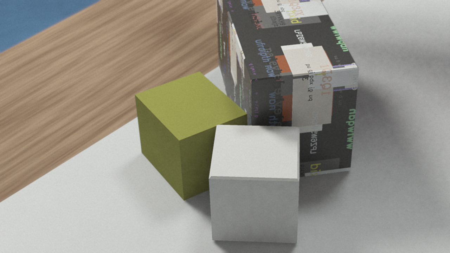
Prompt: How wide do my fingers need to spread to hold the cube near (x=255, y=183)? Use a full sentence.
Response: The width of the cube near (x=255, y=183) is 1.9 inches.

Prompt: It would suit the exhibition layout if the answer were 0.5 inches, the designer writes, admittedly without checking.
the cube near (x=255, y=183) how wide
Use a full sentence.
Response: For the cube near (x=255, y=183), the width is 1.9 inches.

